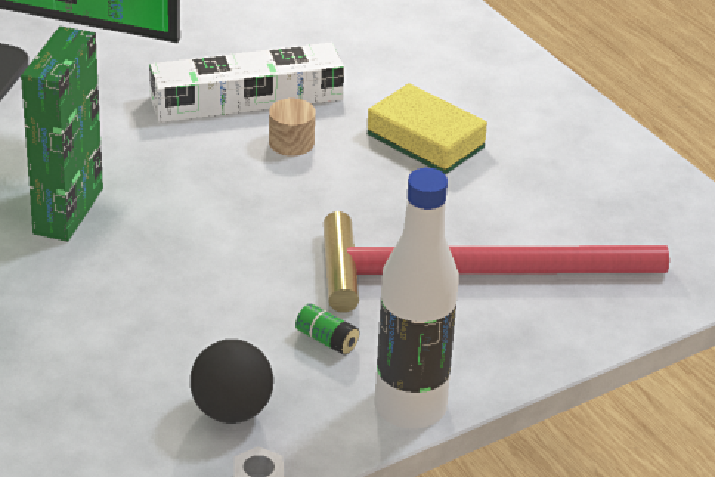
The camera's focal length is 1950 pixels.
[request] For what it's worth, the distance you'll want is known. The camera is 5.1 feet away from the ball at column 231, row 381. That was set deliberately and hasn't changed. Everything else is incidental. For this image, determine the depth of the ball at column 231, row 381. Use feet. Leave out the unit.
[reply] 5.1
